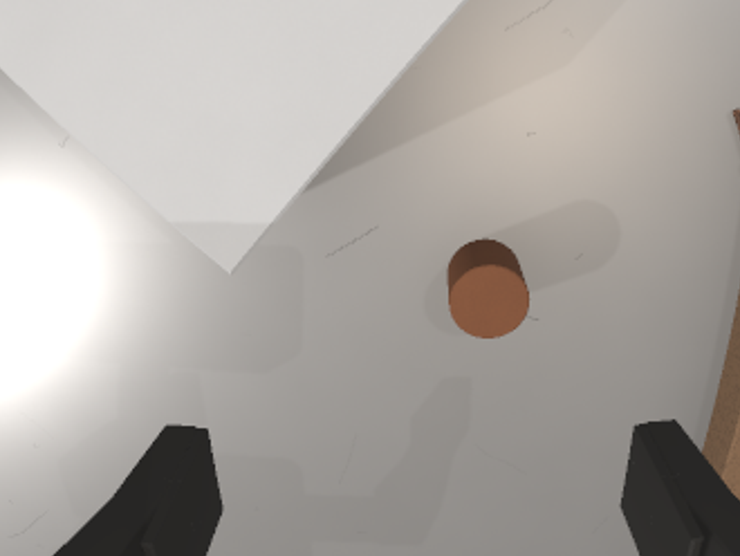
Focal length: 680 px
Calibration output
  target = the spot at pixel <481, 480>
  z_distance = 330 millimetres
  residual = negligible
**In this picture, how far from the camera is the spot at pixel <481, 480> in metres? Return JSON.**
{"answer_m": 0.33}

